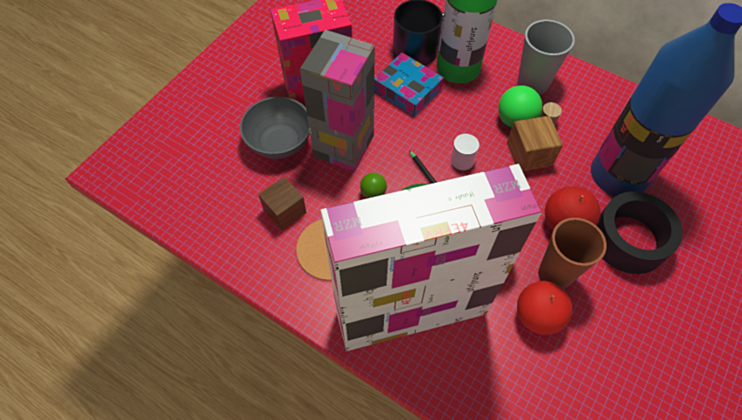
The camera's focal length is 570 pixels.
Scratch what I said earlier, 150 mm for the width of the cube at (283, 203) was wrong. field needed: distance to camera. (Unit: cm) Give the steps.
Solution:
Real span: about 5.2 cm
Edge pixels: (267, 214), (298, 192)
Span in the image = sqrt((298 - 267)^2 + (214 - 192)^2) = 38 px
Distance = focal length * real span / span in the image = 570 * 5.2 / 38 = 78.0 cm
